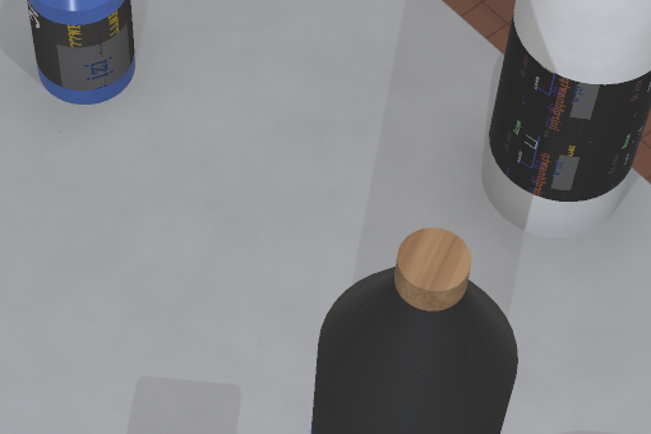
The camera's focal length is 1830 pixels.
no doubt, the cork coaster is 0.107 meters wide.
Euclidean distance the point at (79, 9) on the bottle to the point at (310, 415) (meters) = 0.274
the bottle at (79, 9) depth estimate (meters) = 1.076
